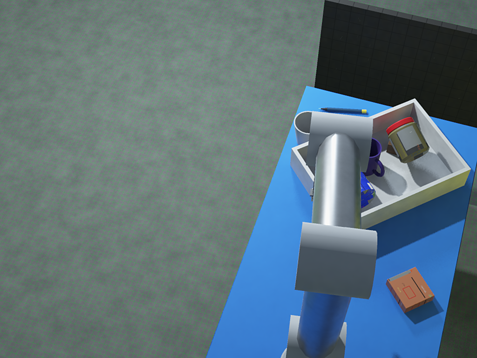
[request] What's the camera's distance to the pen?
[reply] Approx. 2.25 metres.
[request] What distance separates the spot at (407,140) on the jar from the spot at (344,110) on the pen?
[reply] Approx. 0.25 metres.
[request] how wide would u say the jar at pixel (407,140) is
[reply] Approx. 0.08 metres.
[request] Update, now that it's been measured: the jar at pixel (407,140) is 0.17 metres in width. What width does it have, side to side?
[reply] 0.17 metres.
